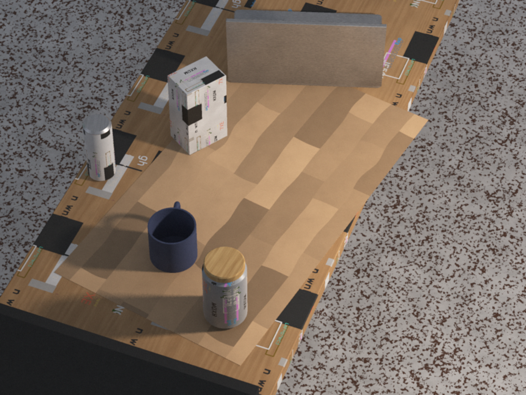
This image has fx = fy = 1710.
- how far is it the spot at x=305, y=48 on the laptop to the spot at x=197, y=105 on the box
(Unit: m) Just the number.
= 0.26
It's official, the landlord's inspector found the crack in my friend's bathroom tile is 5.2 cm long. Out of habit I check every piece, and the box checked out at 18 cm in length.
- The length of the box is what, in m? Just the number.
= 0.18
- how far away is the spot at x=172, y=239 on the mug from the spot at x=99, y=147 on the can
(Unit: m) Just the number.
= 0.22
